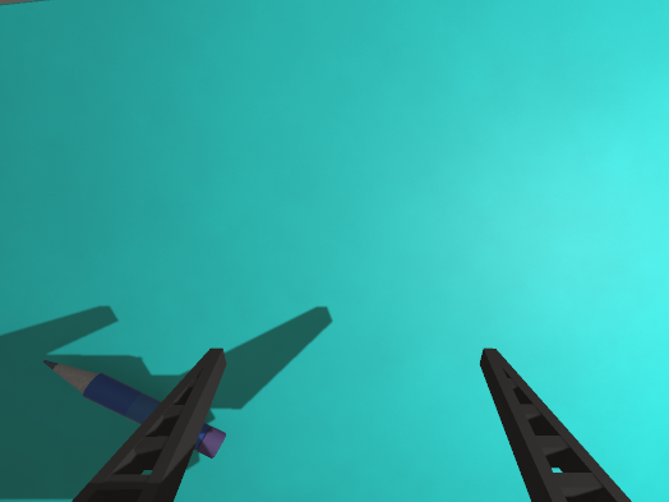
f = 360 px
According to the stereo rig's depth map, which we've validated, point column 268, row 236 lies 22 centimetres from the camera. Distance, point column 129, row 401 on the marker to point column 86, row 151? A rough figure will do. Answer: 15 centimetres
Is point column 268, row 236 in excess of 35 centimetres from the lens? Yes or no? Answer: No
